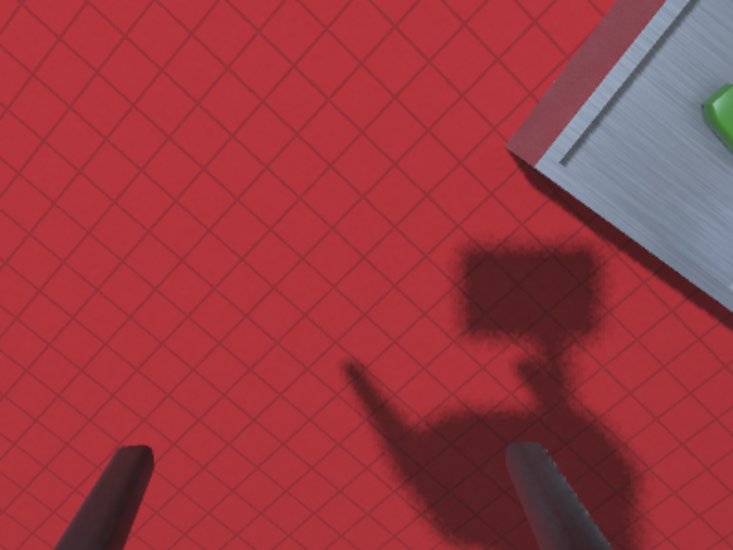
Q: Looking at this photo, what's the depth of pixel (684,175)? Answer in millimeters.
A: Its depth is about 308 millimeters.
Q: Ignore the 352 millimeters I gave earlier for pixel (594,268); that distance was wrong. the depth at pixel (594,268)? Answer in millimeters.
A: About 325 millimeters from the camera.
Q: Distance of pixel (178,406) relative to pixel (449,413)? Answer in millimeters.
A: About 140 millimeters apart.
